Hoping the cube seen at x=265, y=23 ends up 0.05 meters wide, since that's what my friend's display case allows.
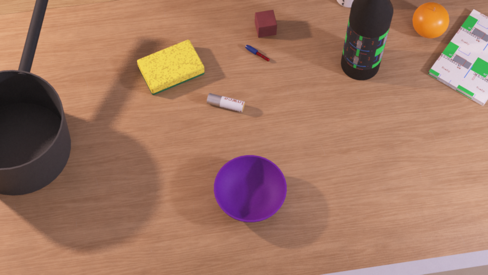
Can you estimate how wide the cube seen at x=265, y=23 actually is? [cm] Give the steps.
Depth ≈ 193.8 cm
Opposite edges: (255, 25), (276, 22)
Size in pixels = sqrt((276 - 255)^2 + (25 - 22)^2) = 21 px
Focal length ≈ 990 px
Actual size = depth * size in pixels / focal length = 193.8 * 21 / 990 = 4.1 cm
